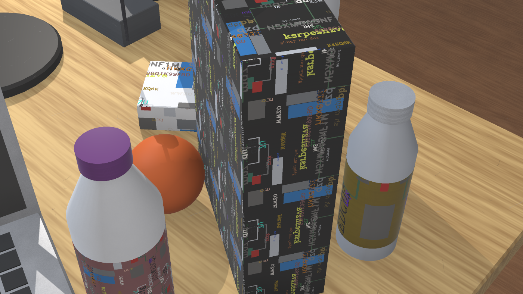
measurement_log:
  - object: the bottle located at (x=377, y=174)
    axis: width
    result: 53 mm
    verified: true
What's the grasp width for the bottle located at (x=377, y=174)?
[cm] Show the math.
Actual span = 5.3 cm (your figure)
Answer: 5.3 cm
